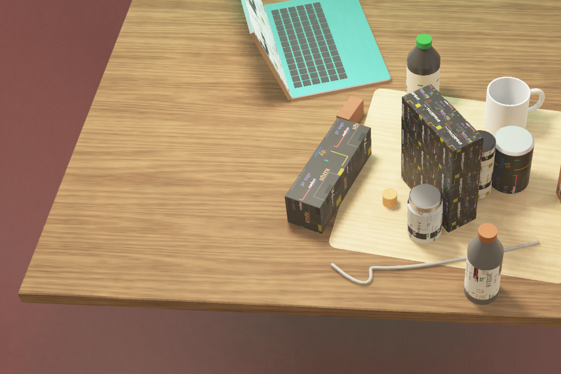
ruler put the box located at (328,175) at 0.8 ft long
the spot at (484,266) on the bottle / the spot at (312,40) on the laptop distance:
2.6 ft
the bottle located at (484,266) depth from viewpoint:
5.3 ft
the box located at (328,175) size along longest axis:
0.8 ft
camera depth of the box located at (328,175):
6 ft
